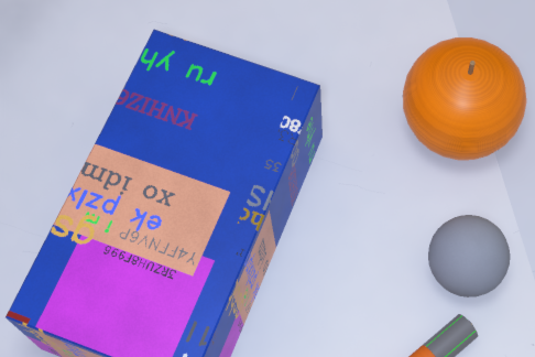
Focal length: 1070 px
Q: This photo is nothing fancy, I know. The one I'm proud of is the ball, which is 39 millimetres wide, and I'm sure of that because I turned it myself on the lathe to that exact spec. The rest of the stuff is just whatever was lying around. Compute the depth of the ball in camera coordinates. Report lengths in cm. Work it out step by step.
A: Physical span ≈ 3.9 cm (given)
Edges: (440, 226), (497, 284)
Apparent span = sqrt((497 - 440)^2 + (284 - 226)^2) = 81 px
Distance from the camera = focal length * physical span / apparent span = 1070 * 3.9 / 81 = 51.5 cm
